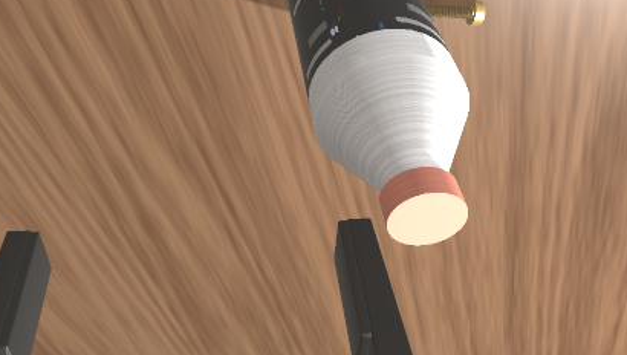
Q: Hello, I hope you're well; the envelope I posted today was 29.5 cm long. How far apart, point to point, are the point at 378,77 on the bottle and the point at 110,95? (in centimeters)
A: 22.9
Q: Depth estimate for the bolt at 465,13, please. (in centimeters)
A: 39.4
